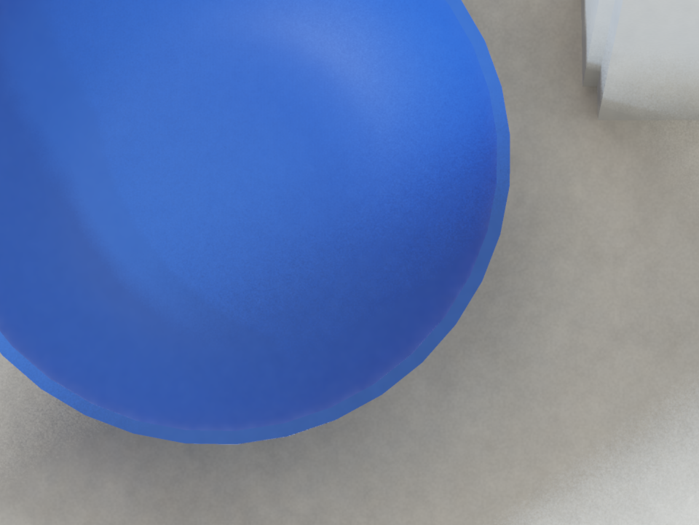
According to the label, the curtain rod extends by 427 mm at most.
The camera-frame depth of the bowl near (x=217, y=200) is 957 mm.
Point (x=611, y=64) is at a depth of 918 mm.
